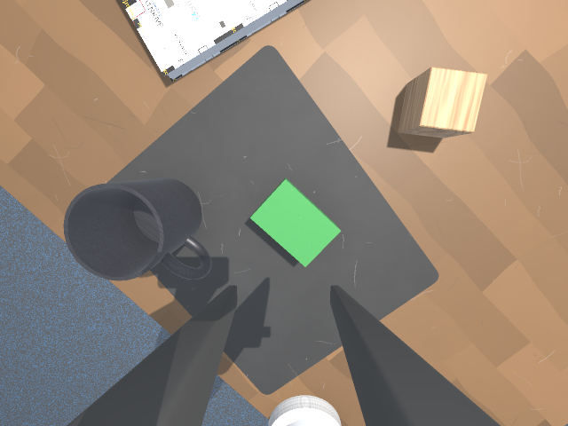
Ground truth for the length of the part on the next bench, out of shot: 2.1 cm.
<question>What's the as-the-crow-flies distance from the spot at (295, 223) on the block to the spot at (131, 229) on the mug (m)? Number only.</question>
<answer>0.168</answer>
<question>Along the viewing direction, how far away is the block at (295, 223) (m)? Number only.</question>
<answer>0.253</answer>
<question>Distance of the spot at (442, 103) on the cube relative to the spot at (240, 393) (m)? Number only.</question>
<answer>0.376</answer>
